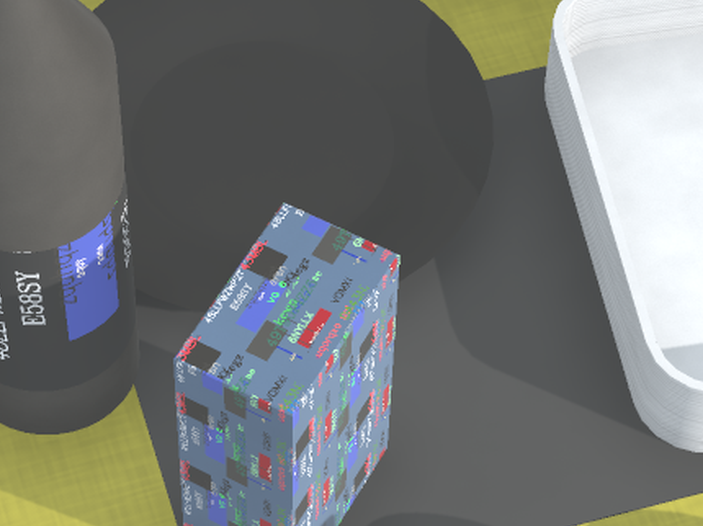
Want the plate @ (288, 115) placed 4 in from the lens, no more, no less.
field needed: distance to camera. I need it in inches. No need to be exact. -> 56 in
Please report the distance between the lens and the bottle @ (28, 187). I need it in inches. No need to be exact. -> 45 in
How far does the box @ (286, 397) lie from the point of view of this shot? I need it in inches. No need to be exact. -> 44 in
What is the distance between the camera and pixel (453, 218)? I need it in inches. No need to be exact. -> 53 in
